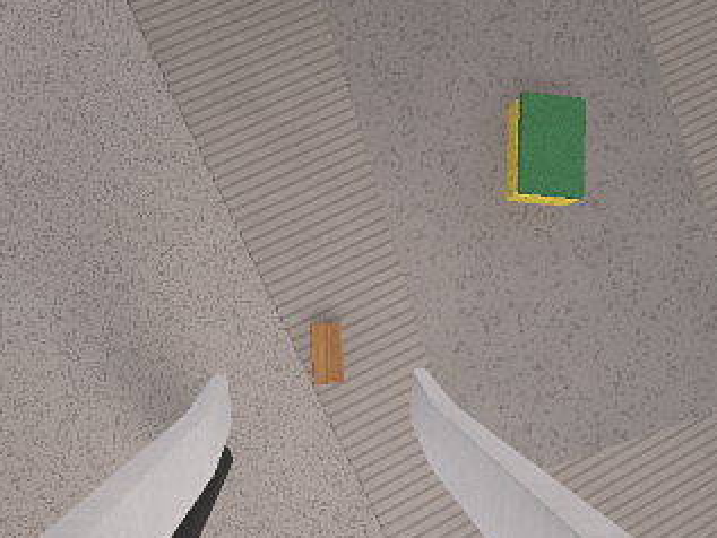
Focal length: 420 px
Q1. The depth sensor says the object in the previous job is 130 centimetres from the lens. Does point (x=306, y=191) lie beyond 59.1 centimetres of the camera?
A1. no

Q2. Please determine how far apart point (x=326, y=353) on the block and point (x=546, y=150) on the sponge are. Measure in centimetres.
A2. 27.7

